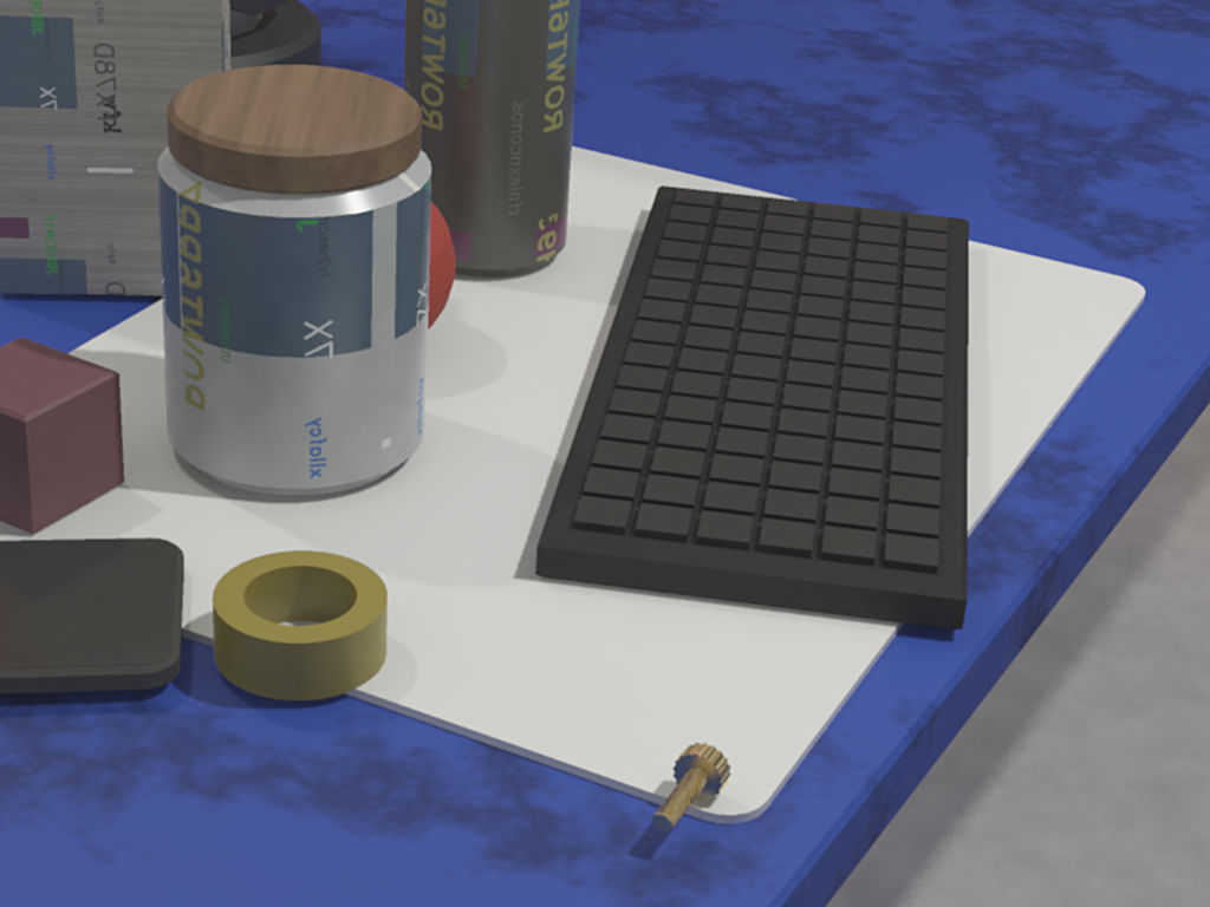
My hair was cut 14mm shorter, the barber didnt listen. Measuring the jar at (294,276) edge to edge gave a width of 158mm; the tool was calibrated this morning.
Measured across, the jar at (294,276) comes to 158mm.
